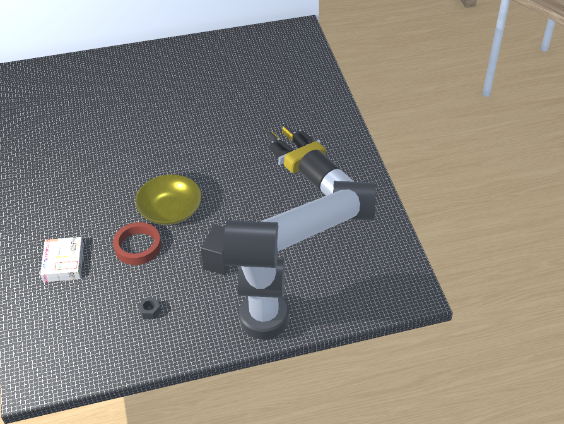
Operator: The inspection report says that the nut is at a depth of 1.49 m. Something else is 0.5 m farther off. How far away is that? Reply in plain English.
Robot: It works out to 1.99 m.
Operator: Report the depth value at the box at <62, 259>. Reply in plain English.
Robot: Depth: 1.53 m.
